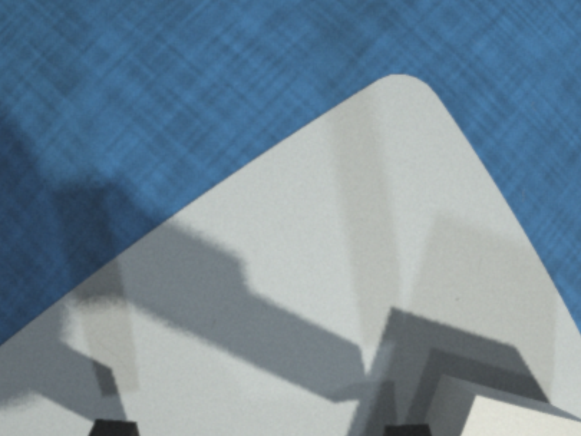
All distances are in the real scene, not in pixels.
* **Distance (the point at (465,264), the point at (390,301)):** 2.4 cm
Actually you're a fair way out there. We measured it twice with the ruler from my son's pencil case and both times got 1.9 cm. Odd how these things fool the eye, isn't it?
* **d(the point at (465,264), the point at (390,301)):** 1.9 cm
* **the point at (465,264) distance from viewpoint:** 11.1 cm
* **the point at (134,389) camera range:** 10.4 cm
